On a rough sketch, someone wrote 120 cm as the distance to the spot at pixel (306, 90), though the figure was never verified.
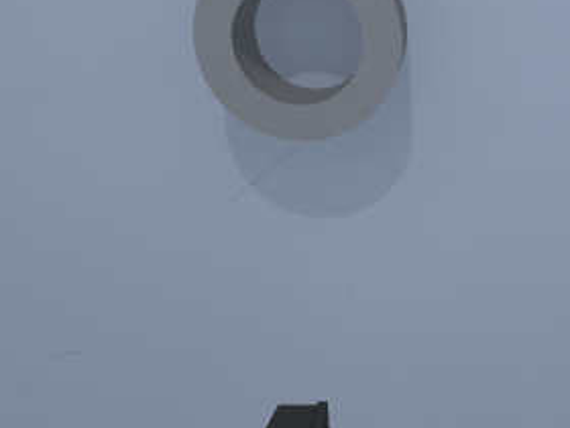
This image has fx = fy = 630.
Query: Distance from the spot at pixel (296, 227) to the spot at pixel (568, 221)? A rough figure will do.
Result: 8 cm
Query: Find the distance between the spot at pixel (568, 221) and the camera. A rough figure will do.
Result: 17 cm
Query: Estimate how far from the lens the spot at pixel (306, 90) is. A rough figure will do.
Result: 17 cm
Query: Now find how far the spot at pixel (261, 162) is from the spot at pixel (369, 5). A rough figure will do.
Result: 6 cm
